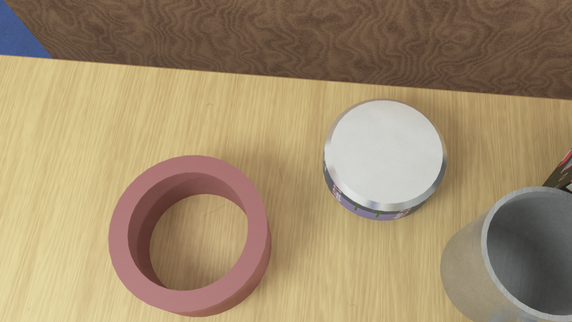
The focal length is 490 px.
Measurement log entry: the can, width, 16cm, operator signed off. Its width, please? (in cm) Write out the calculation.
Actual size = 16.0 cm (as stated)
Answer: 16.0 cm
